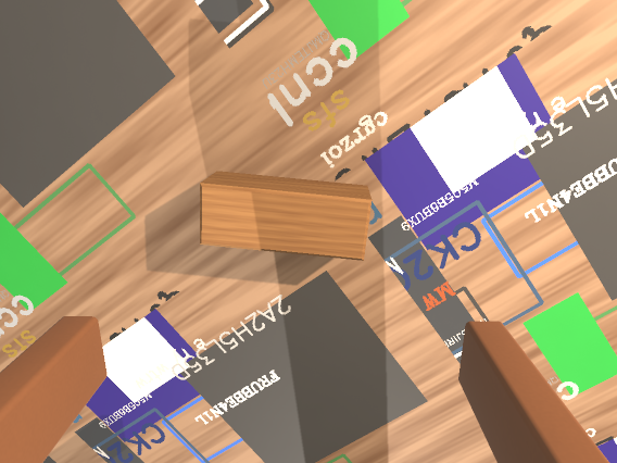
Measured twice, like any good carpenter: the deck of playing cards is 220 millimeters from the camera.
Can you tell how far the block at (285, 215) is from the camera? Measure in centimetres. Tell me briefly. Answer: 21.7 cm.
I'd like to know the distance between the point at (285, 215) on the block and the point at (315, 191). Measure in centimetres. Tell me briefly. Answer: They're about 1.9 cm apart.
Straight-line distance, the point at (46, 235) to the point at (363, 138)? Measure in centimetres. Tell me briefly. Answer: roughly 19.3 cm
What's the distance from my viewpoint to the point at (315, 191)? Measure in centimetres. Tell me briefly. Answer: Maybe 22 cm.
